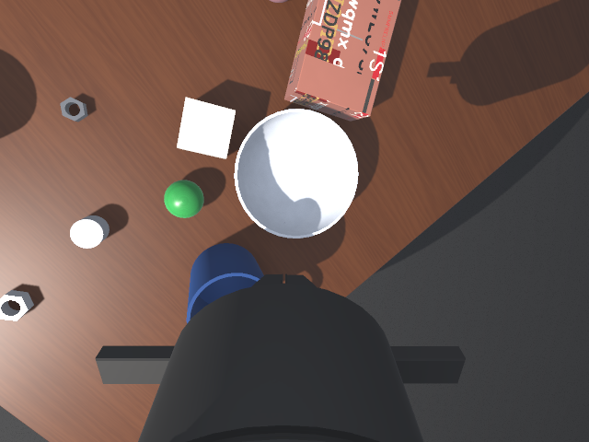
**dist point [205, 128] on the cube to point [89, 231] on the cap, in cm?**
Approx. 15.3cm.

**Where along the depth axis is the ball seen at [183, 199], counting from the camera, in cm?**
Approx. 34.3cm.

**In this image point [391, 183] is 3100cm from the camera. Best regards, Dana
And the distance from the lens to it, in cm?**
3100cm can't be right. It looks like about 44.3cm.

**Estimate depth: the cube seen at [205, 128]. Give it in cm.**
Approx. 33cm.

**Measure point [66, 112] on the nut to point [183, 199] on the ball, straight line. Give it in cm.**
Approx. 13.6cm.

